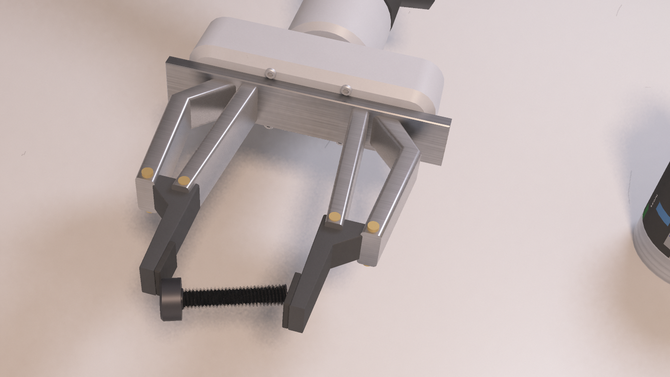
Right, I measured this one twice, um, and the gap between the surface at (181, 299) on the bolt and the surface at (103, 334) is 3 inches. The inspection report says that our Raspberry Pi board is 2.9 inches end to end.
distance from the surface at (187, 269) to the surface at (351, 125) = 3.4 inches.
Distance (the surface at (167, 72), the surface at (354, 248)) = 3.6 inches.
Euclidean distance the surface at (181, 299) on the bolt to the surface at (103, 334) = 3 inches.
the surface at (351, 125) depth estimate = 10.8 inches.
